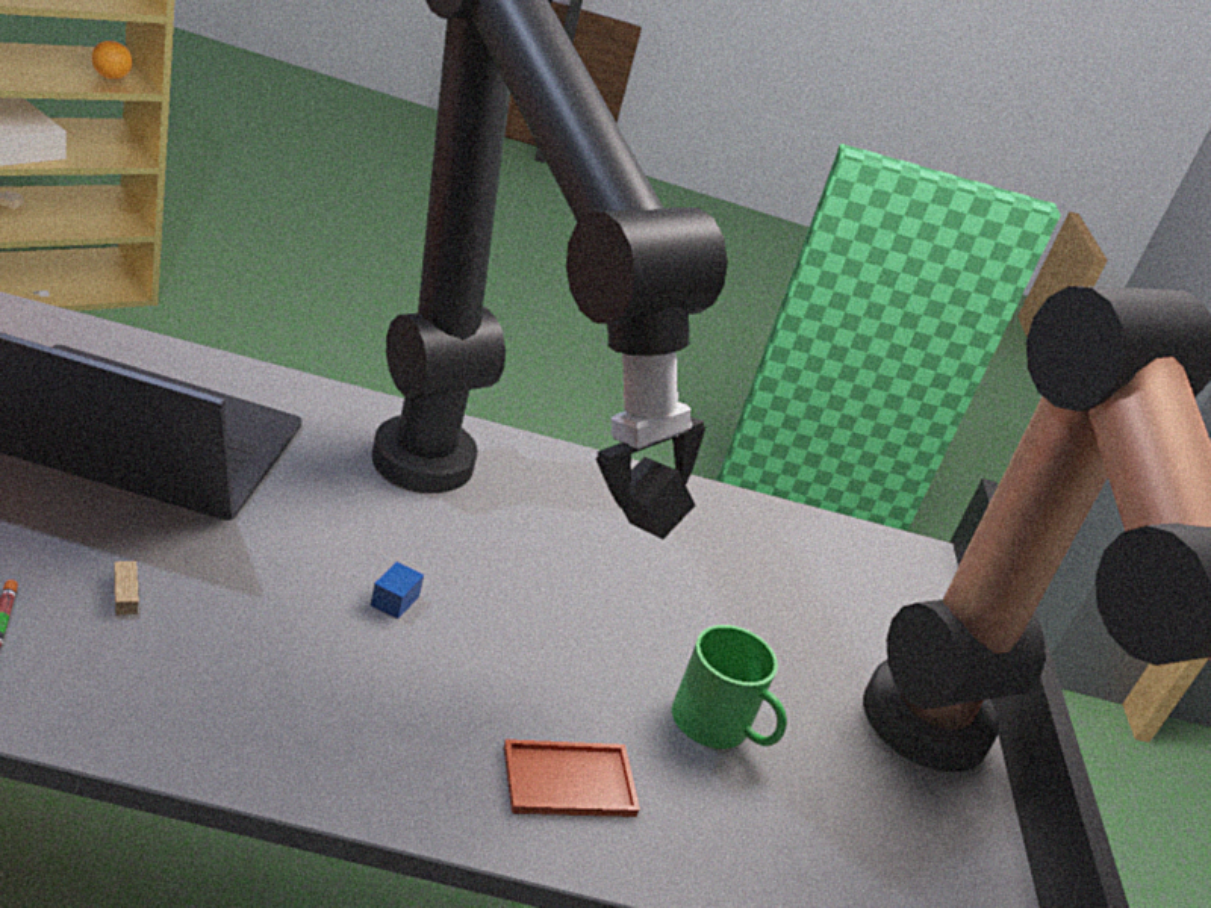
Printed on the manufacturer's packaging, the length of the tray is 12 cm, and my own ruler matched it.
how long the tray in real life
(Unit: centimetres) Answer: 12 cm
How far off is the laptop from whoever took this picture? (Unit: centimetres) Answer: Approx. 124 cm
